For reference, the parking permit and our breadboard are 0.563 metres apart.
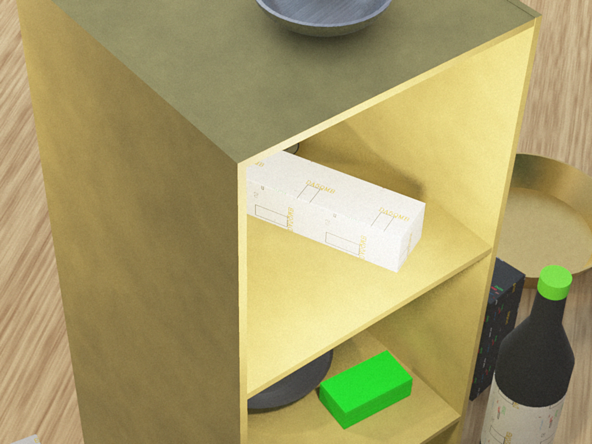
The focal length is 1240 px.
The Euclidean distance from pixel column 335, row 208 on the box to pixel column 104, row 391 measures 0.31 metres.
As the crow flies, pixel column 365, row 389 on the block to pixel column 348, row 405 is 0.025 metres.
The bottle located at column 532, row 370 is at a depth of 1.223 metres.
